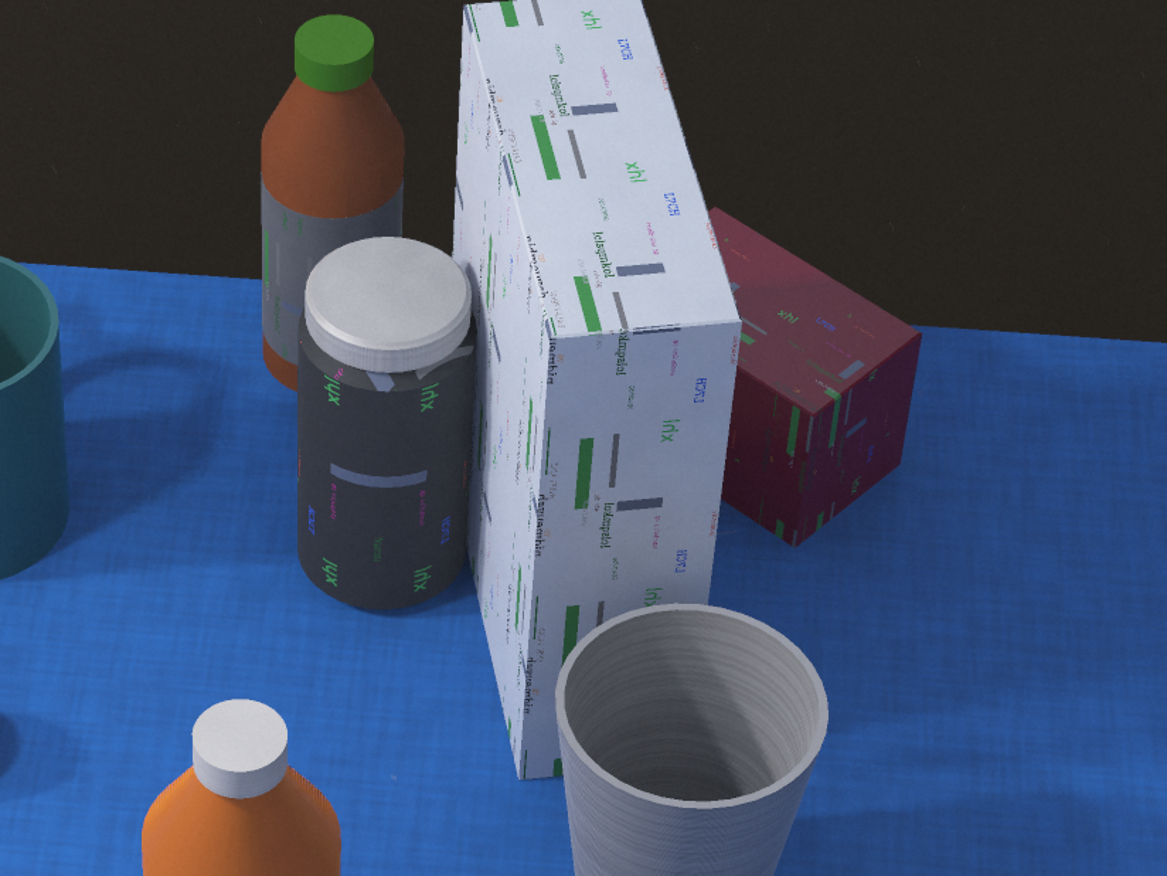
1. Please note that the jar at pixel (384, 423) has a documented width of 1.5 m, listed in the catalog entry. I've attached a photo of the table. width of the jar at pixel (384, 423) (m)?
It looks closer to 0.06 m, so I'd double-check that 1.5 m.
